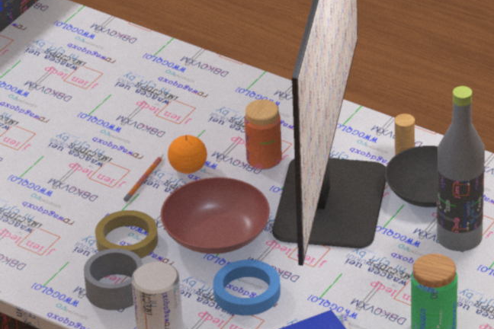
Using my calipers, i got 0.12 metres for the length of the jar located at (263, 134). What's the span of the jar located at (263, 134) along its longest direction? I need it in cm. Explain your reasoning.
Real span = 12.0 cm (your figure)
There's nothing to calculate: the length is 12.0 cm.
